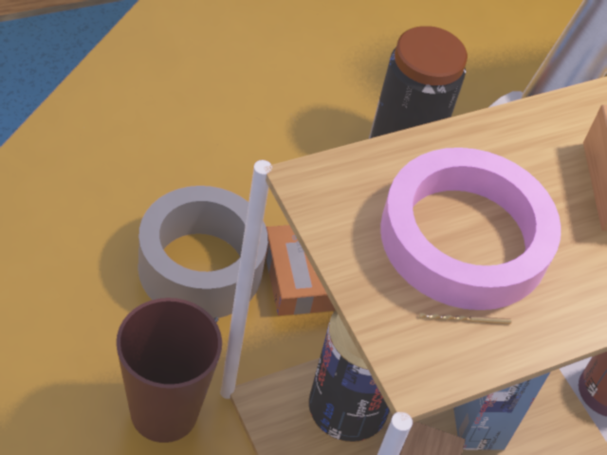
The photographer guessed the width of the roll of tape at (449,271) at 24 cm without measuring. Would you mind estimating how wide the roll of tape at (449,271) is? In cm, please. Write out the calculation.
Depth: about 68.0 cm
Opposite edges: (390, 189), (547, 268)
Span in the image = sqrt((547 - 390)^2 + (268 - 189)^2) = 176 px
Focal length: about 1150 px
True span = depth * span in the image / focal length = 68.0 * 176 / 1150 = 10.4 cm
